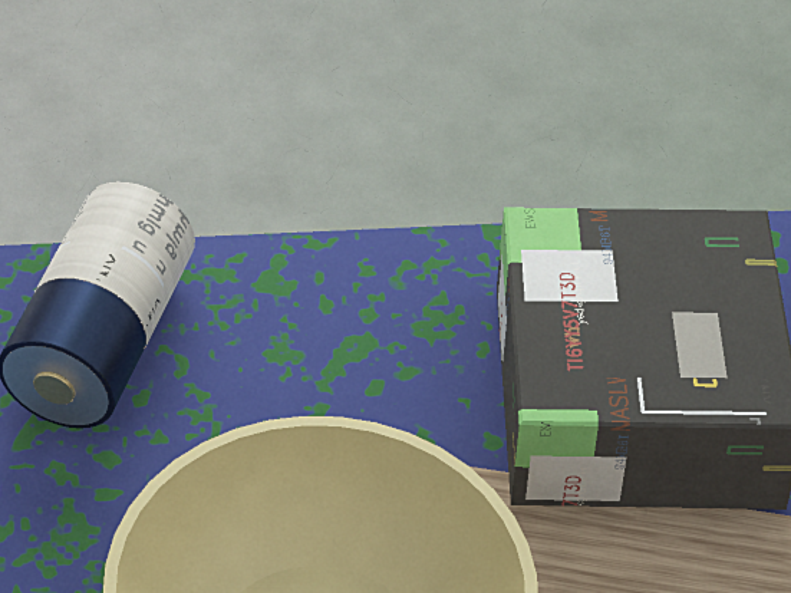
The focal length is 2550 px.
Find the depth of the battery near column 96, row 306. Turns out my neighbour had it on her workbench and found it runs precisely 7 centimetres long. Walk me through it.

Physical size ≈ 7.0 cm (given)
Endpoints: (39, 417), (153, 189)
Size in the image = √((153 - 39)² + (417 - 189)²) = 255 px
Depth = focal length · physical size / size in the image = 2550 · 7.0 / 255 = 70.0 cm
